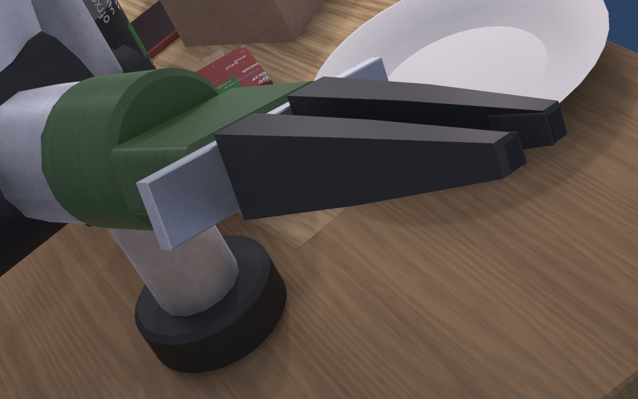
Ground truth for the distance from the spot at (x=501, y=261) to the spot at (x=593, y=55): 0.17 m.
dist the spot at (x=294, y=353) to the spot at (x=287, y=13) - 0.37 m.
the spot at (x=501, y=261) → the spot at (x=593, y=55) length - 0.17 m.
